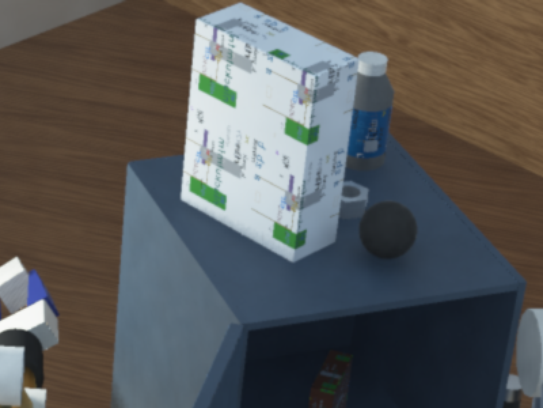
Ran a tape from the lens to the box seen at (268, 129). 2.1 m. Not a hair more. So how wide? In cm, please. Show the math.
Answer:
Distance = 210.0 cm (from the question)
Endpoints: (188, 122), (348, 143)
Size in pixels = √((348 − 188)² + (143 − 122)²) = 161 px
Focal length ≈ 2180 px
Real size = distance × size in pixels ÷ focal length = 210.0 × 161 ÷ 2180 = 15.5 cm
